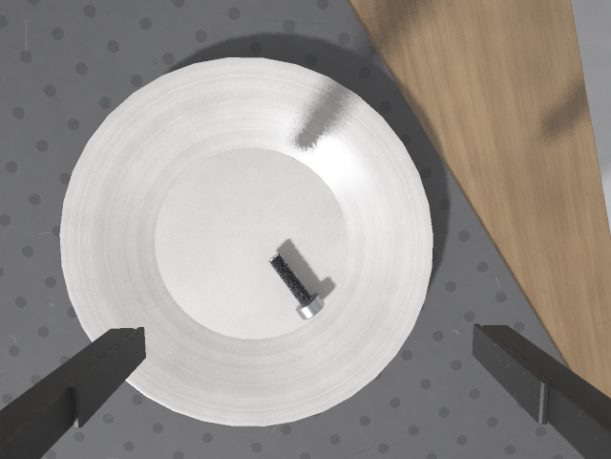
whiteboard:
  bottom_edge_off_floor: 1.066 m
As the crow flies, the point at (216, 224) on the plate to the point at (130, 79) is 0.09 m.
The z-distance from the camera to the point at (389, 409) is 0.233 m.
